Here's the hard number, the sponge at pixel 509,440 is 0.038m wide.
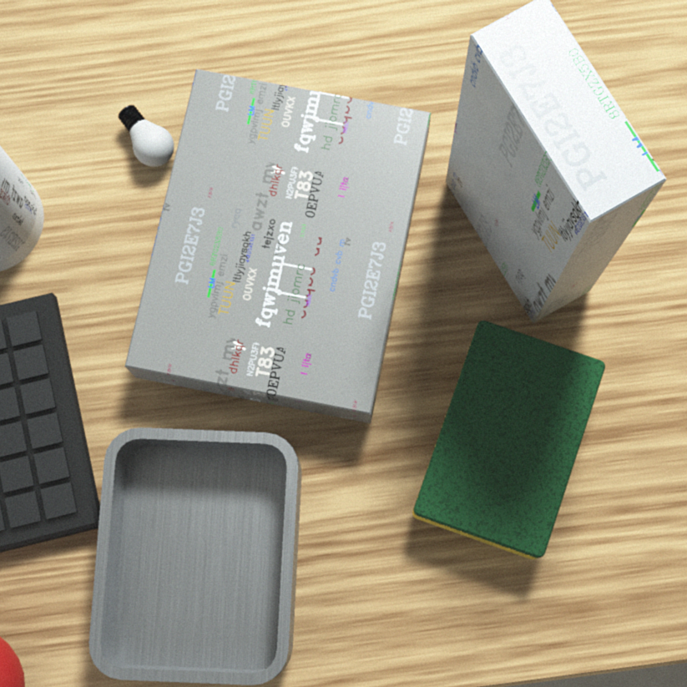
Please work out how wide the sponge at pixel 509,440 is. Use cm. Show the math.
Actual size = 3.8 cm (given)
Answer: 3.8 cm
